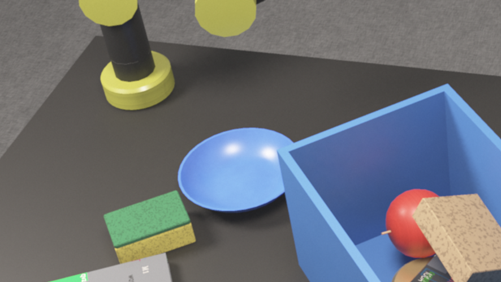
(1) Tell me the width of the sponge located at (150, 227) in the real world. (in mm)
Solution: 91 mm.
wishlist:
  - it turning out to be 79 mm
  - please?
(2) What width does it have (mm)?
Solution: 91 mm.
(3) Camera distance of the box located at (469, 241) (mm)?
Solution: 1090 mm.
